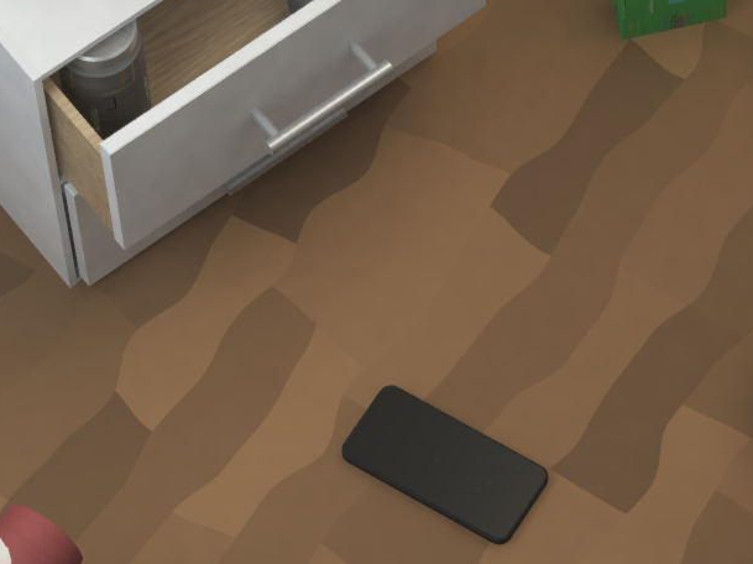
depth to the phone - 3.63 metres.
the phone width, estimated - 0.07 metres.
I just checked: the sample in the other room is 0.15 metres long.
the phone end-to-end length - 0.14 metres.
